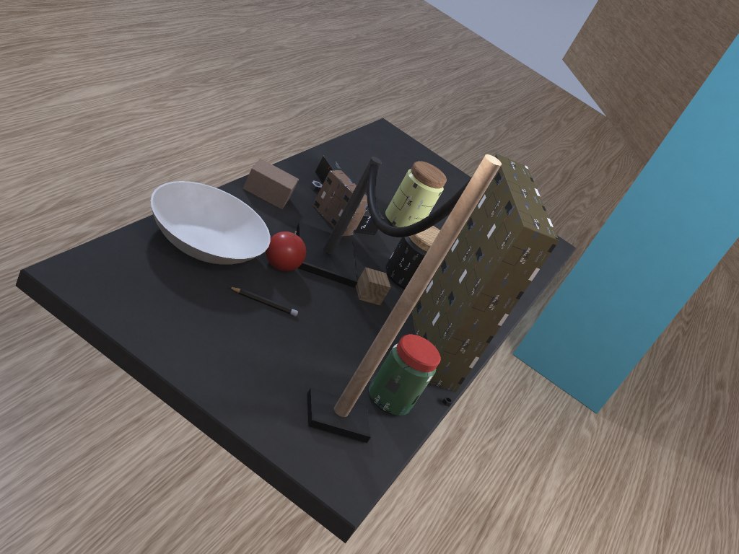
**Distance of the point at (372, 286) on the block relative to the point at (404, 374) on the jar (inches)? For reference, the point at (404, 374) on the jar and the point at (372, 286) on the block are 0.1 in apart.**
It looks closer to 10.1 in, so I'd double-check that 0.1 in.

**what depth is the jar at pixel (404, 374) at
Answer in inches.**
48.6 in from the camera.

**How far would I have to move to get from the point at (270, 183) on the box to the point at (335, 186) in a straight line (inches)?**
I'd say 4.4 in.

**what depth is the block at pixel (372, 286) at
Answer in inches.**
Approximately 57.5 in.

